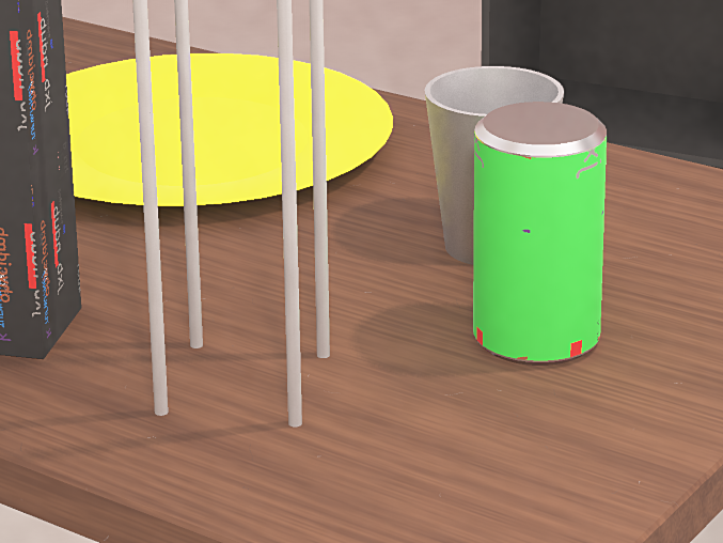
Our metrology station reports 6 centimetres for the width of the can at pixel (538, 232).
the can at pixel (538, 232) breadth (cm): 6
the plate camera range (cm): 135
